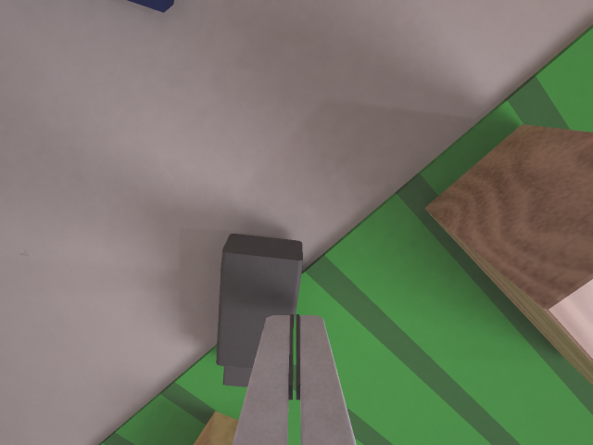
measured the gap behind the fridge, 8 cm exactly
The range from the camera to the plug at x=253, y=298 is 9 cm.
